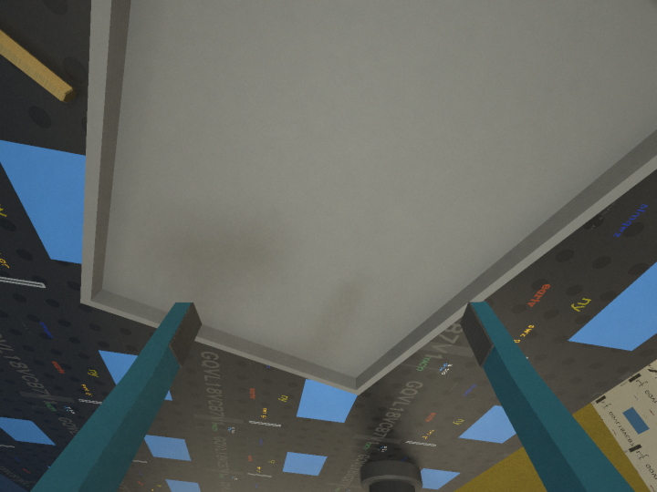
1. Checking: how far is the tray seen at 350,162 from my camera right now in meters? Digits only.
0.151
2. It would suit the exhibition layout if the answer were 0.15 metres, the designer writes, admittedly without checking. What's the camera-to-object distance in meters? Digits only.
0.151
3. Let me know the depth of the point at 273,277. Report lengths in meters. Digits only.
0.202
